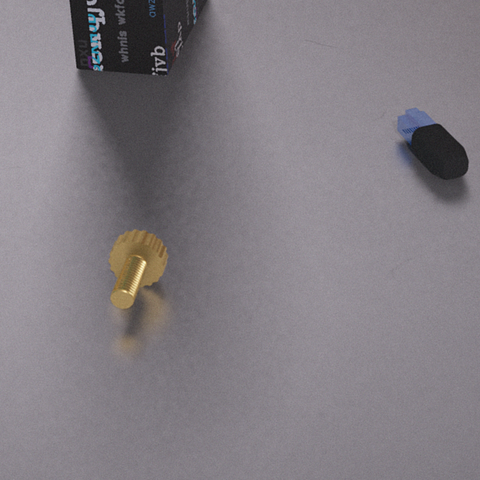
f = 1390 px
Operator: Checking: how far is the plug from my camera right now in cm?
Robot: 53.4cm
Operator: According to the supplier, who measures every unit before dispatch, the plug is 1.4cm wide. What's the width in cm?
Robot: 1.4cm
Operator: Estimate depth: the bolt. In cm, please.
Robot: 43.4cm
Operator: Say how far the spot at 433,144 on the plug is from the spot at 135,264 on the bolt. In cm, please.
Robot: 12.4cm
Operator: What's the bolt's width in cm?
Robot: 1.7cm
